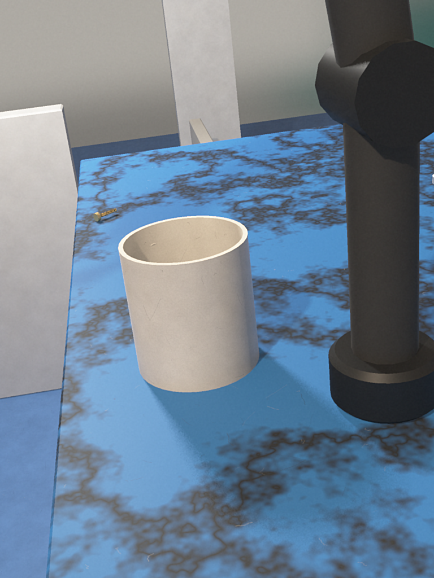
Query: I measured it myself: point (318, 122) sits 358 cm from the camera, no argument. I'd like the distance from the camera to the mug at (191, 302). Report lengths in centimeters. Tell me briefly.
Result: Along the camera's viewing axis, the mug at (191, 302) is 37 cm out.
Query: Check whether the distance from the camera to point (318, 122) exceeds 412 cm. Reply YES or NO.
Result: NO
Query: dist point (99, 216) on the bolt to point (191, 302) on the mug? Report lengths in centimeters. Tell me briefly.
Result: The distance from point (99, 216) on the bolt to point (191, 302) on the mug is 29 cm.
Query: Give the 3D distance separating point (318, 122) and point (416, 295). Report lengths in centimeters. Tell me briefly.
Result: As the crow flies, point (318, 122) to point (416, 295) is 335 cm.
